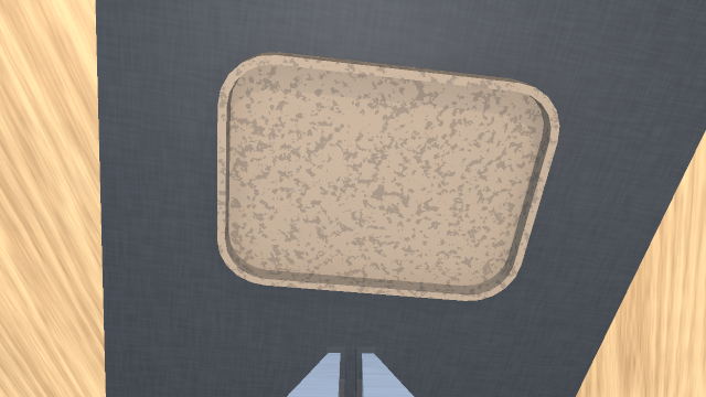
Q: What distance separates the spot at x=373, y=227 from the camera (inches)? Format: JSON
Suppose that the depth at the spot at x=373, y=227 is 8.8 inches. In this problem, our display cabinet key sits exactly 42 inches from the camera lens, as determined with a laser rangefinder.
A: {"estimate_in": 8.8}
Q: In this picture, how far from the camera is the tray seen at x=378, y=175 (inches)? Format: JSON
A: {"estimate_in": 8.4}
